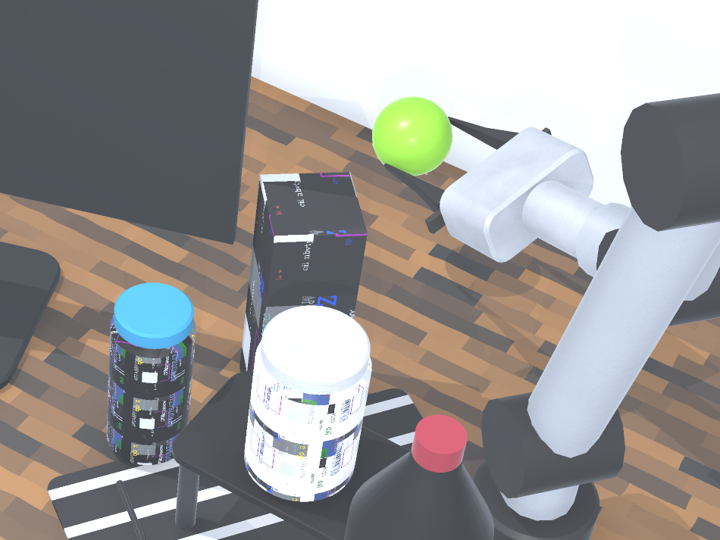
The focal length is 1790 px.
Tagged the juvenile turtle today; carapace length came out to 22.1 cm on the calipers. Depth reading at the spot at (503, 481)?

Measured from the camera, the spot at (503, 481) is 131.7 cm away.

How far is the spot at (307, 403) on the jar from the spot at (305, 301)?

In the real scene, the spot at (307, 403) on the jar and the spot at (305, 301) are separated by 15.3 cm, point to point.

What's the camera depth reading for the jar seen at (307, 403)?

Seen from the camera, the jar seen at (307, 403) lies at a depth of 119.4 cm.

